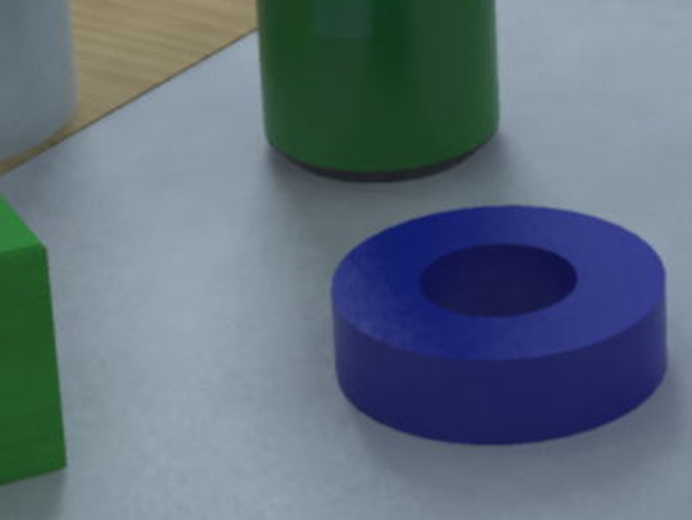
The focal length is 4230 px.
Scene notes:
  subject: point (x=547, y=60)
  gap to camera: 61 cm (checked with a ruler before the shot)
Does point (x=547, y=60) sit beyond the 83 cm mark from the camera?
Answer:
No
